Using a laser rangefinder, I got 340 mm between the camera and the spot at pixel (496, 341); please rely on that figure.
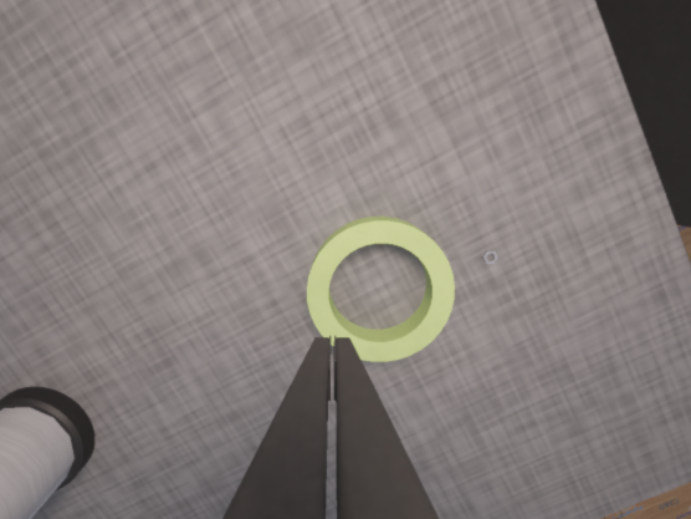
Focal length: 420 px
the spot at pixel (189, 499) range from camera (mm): 373
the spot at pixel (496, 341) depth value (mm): 340
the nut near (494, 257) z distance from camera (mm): 320
